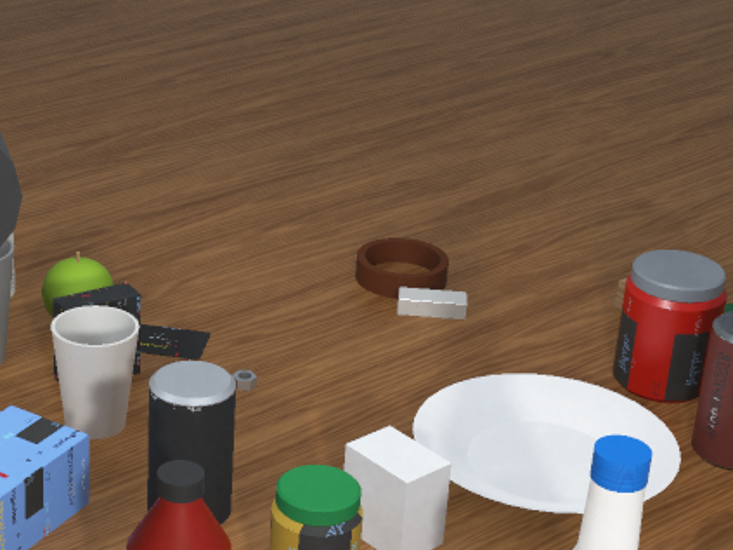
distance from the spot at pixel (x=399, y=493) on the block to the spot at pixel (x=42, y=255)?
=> about 0.61 m
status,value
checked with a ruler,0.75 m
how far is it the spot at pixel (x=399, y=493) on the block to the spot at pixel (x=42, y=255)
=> 0.75 m
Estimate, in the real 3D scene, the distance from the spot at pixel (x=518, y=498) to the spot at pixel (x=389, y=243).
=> about 0.55 m
